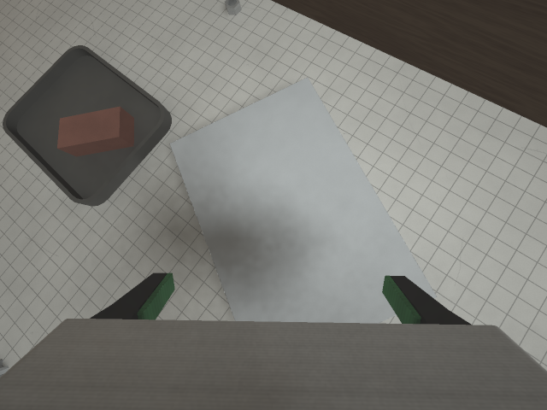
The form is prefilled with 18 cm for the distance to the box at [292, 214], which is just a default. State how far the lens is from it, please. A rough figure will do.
roughly 19 cm
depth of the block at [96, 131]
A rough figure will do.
roughly 24 cm
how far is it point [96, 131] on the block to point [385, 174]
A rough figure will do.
roughly 28 cm
